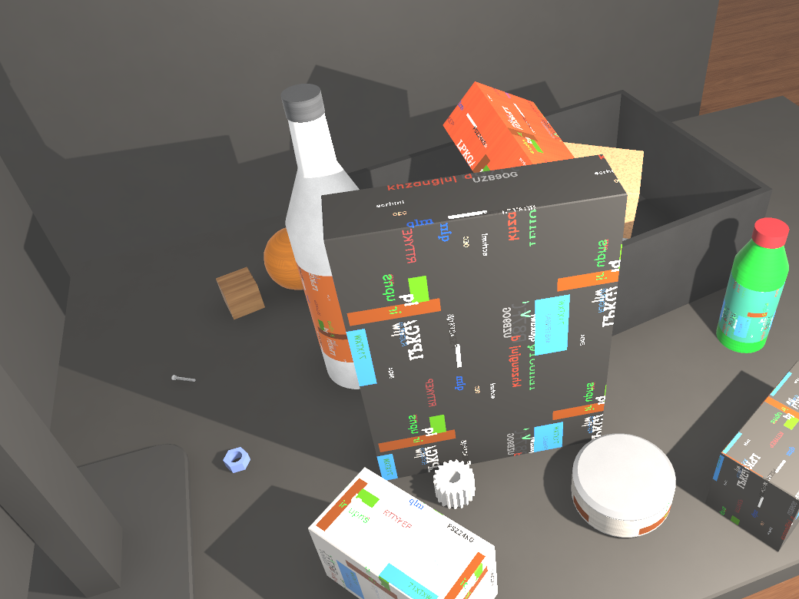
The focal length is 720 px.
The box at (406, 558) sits 51 centimetres from the camera.
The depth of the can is 59 centimetres.
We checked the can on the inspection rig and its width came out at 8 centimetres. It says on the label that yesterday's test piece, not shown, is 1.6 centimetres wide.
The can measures 8 centimetres across.
